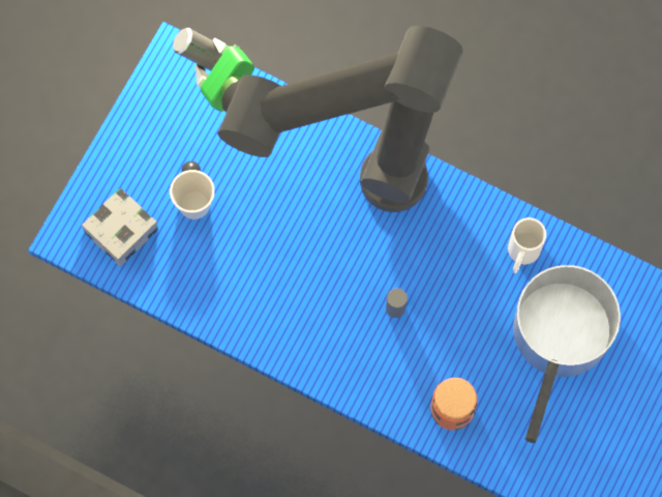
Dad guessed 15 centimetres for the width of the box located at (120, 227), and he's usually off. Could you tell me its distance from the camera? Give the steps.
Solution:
Actual size ≈ 11.2 cm
Endpoints: (100, 247), (140, 207)
Size in pixels = √((140 − 100)² + (247 − 207)²) = 57 px
Focal length ≈ 2120 px
Distance = focal length × actual size / size in pixels = 2120 × 11.2 / 57 = 416.6 cm
